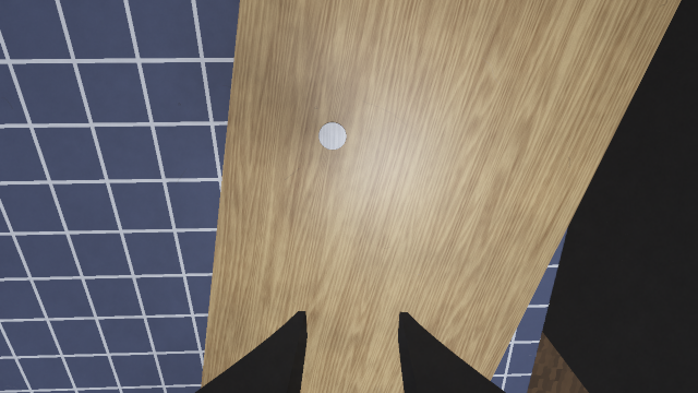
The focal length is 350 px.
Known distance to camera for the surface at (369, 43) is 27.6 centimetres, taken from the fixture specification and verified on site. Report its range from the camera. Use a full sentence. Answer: The camera sees the surface at (369, 43) at a depth of 27.6 centimetres.
